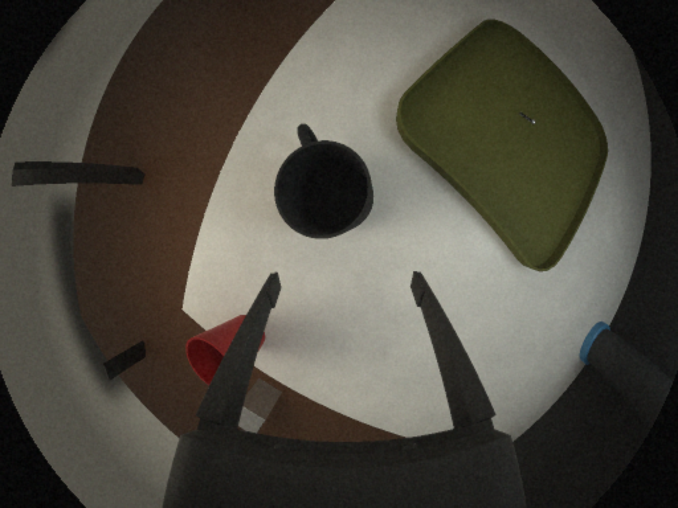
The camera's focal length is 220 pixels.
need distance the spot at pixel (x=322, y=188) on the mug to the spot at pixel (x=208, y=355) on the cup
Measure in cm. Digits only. 27.2
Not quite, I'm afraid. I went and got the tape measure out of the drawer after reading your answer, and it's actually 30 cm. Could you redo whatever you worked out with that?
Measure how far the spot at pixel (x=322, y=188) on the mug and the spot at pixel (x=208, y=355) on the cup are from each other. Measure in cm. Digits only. 30
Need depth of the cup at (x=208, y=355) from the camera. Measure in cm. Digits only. 27.8
